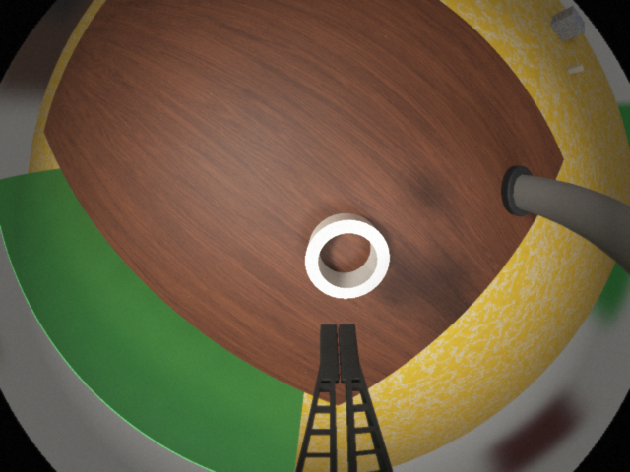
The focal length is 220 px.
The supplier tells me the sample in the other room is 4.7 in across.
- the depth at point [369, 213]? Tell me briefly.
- It's roughly 11.7 in from the lens.
